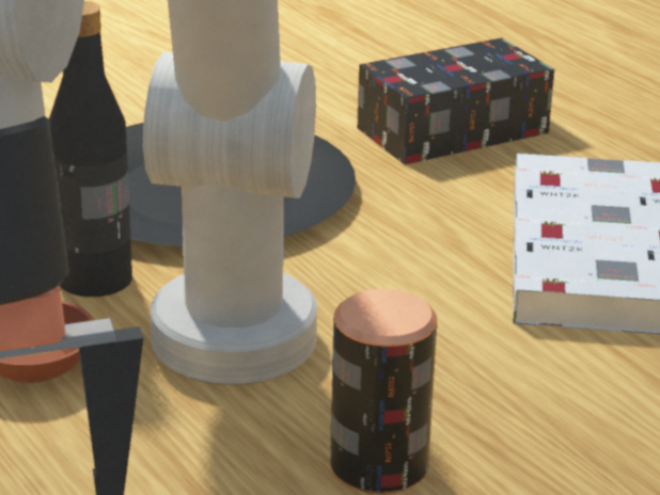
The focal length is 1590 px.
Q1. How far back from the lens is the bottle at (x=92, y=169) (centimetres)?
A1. 120.2

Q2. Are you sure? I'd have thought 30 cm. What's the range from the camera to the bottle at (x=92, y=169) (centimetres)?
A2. 120.2

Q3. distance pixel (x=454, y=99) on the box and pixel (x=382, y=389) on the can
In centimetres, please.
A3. 53

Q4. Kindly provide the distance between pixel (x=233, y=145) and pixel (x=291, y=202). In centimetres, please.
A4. 32.7

